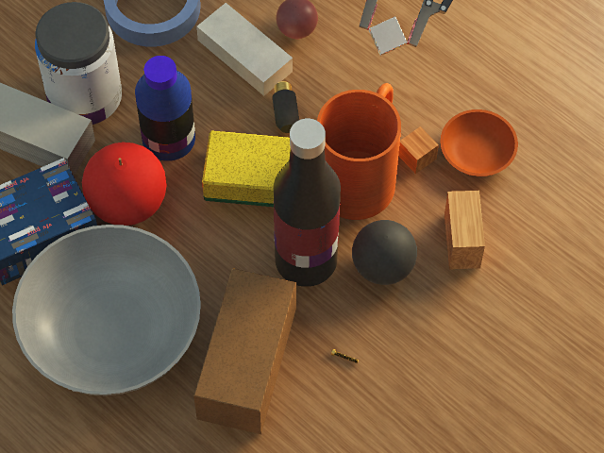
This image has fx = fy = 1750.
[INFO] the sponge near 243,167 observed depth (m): 1.7
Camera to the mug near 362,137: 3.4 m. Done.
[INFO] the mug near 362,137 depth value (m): 3.4
